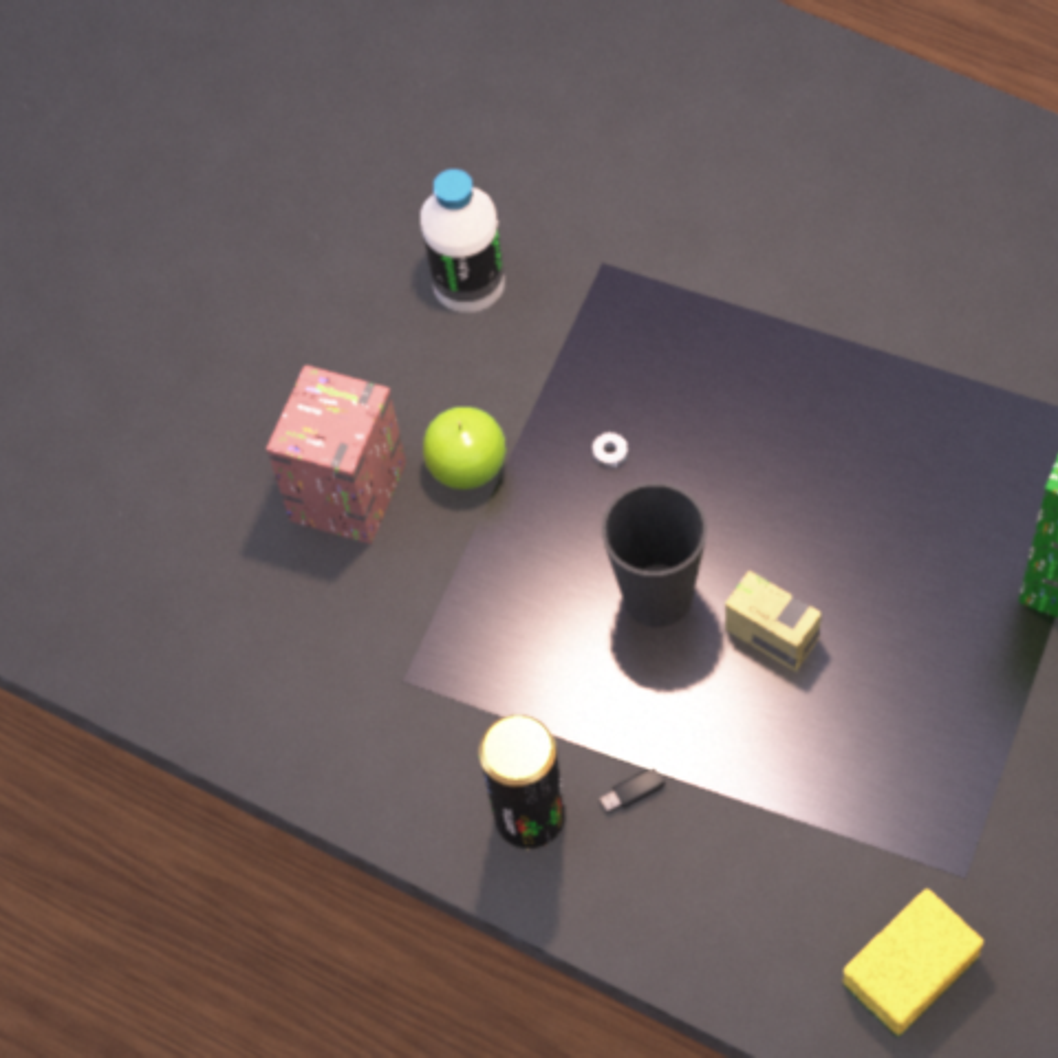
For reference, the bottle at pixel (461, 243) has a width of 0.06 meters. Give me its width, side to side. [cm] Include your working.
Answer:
True size ≈ 6.0 cm (as stated)
Answer: 6.0 cm
